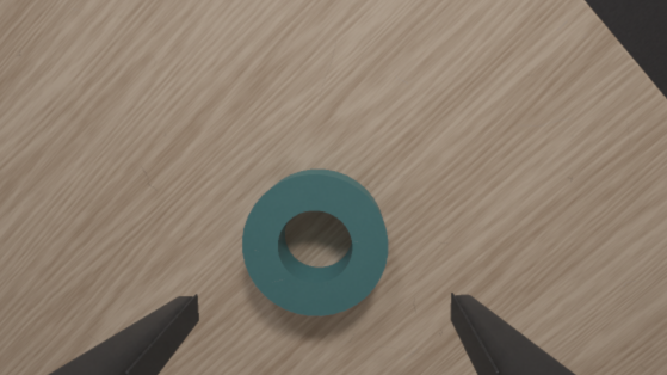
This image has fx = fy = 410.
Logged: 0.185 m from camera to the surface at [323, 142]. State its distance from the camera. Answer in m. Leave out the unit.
0.185
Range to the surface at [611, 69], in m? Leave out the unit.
0.174
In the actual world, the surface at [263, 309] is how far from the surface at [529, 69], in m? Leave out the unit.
0.166
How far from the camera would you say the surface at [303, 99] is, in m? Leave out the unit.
0.182
